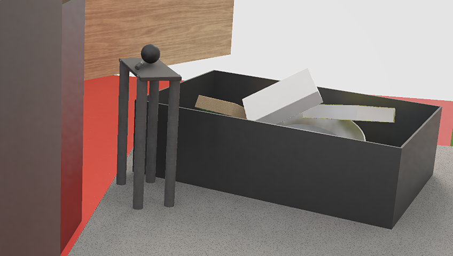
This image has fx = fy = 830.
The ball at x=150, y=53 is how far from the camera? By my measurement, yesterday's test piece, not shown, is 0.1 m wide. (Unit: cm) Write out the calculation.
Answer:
True span ≈ 3.8 cm
Edge pixels: (141, 53), (159, 53)
Span in pixels = 159 - 141 = 18 px
Distance = focal length × true span / span in pixels = 830 × 3.8 / 18 = 175.2 cm
